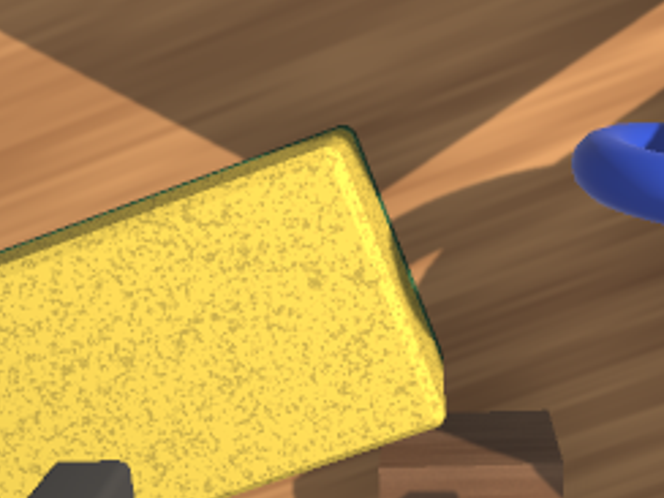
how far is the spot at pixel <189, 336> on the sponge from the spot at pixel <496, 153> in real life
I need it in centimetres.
7.2 centimeters or so.

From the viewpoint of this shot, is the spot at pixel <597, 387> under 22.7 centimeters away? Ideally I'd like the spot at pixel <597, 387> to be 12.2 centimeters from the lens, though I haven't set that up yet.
Yep

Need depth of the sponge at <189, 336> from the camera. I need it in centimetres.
Somewhere near 16.6 centimeters.

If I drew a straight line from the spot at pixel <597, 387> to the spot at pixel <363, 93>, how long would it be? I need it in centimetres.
About 8.3 centimeters.

